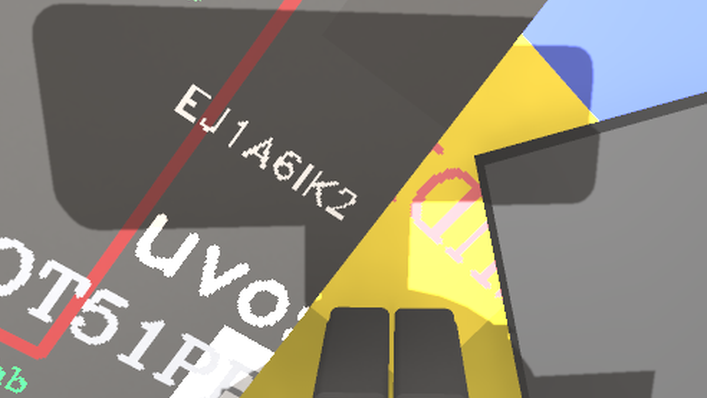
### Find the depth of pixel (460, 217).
Seen from the camera, pixel (460, 217) lies at a depth of 110 millimeters.

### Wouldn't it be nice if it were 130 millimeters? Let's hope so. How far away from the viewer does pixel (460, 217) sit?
The distance from the camera to pixel (460, 217) is 110 millimeters.

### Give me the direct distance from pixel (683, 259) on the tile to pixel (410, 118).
From pixel (683, 259) on the tile to pixel (410, 118) it is 62 millimeters.

